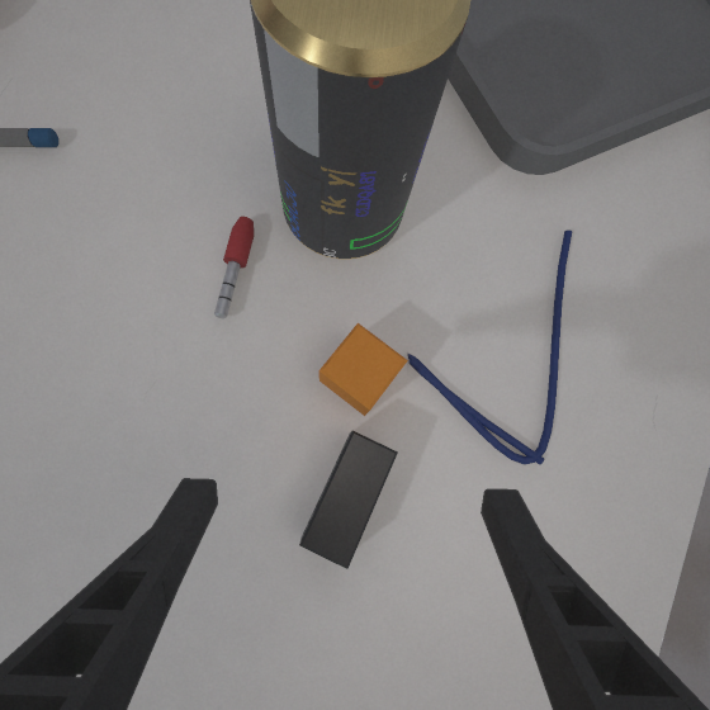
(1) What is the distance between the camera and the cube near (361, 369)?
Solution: 19.2 cm
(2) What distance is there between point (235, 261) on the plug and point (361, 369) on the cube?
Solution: 8.9 cm
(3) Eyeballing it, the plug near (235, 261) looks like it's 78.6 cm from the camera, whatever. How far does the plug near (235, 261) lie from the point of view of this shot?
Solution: 22.1 cm
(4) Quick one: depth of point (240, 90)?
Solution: 25.6 cm
